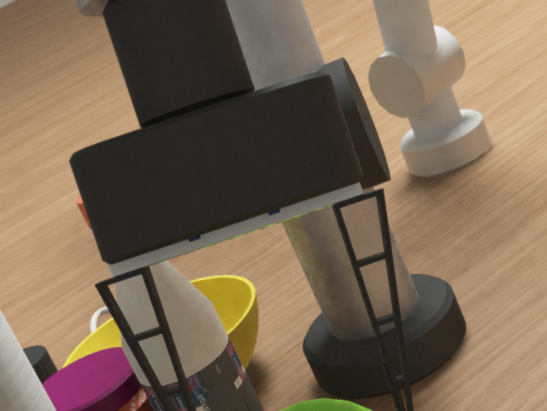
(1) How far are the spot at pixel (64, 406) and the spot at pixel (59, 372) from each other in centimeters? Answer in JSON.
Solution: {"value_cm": 5.6}
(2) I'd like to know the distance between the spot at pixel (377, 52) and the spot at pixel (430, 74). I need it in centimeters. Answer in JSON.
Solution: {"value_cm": 60.7}
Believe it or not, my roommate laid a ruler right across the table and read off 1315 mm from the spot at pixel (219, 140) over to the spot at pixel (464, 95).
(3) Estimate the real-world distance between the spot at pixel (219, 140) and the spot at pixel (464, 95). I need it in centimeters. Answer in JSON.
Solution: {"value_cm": 131.5}
